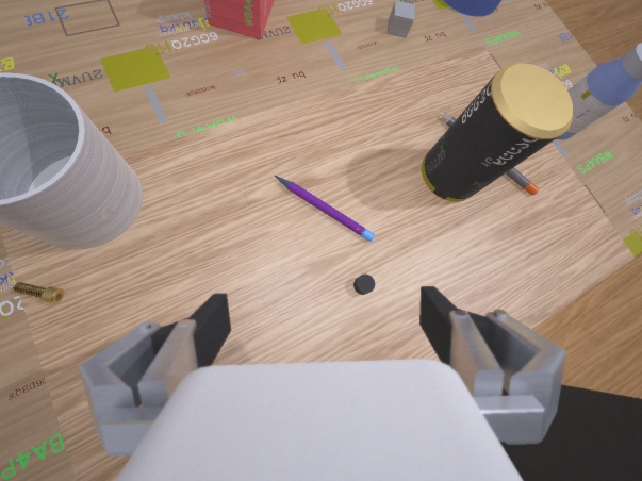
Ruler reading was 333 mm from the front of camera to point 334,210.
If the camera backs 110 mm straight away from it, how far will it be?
443 mm
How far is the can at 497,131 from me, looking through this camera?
about 255 mm
